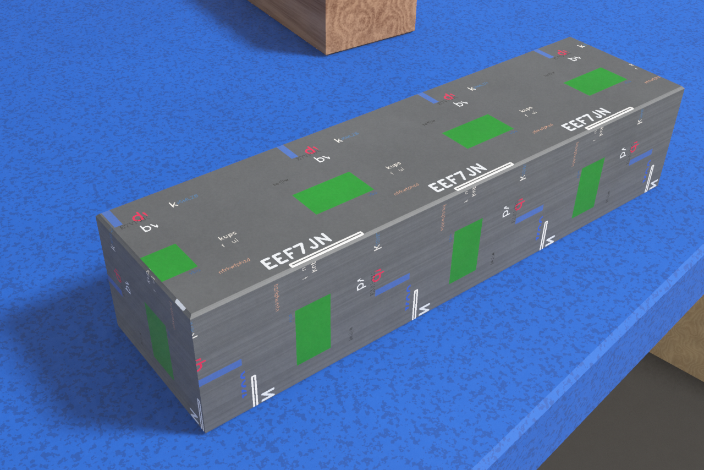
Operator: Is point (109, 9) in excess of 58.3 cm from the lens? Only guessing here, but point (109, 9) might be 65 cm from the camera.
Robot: no
